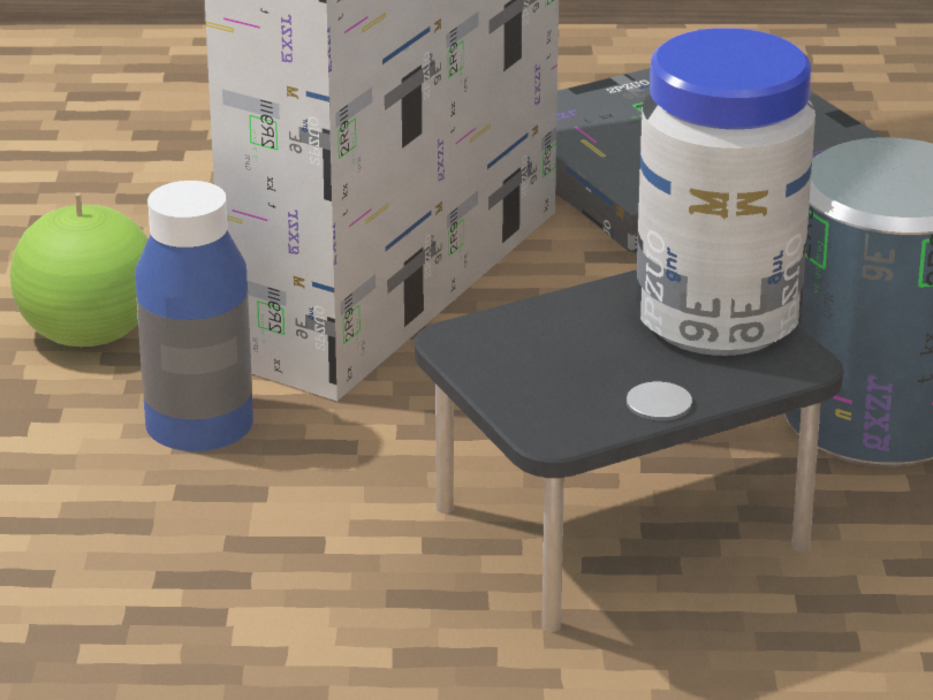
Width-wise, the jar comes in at 5.9 centimeters.
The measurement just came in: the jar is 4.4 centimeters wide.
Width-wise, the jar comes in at 4.4 centimeters.
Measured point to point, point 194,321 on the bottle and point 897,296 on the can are 19.8 centimeters apart.
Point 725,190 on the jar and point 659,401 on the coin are 5.7 centimeters apart.
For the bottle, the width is 3.2 centimeters.
